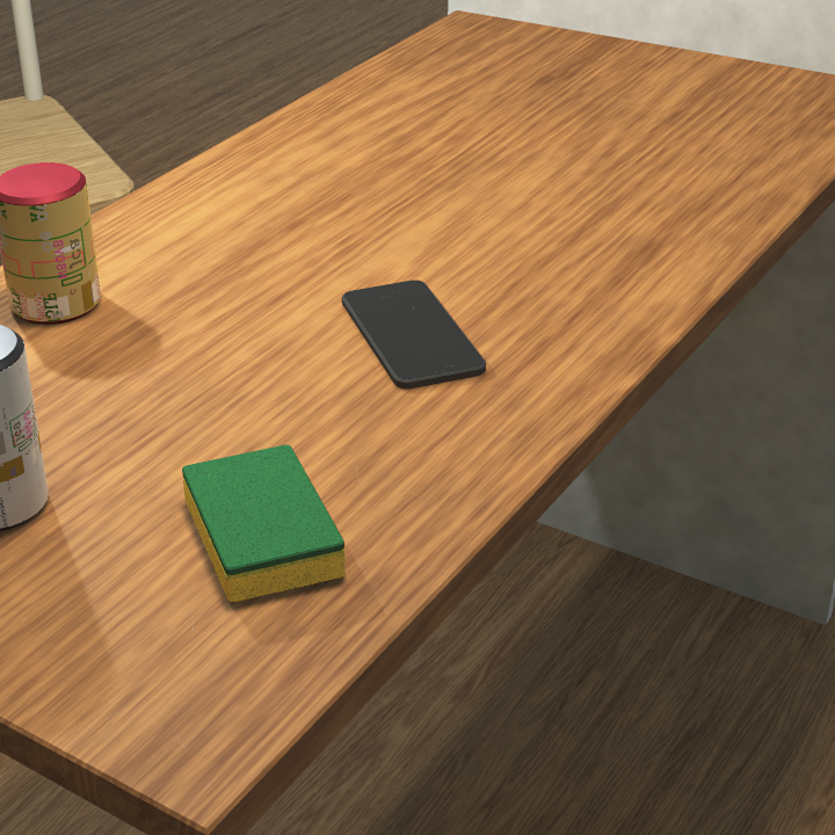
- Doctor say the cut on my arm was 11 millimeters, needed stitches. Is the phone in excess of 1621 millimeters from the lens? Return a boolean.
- False
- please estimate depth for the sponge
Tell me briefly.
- Depth: 922 millimeters.
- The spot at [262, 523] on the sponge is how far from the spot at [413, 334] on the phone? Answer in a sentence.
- The distance is about 279 millimeters.
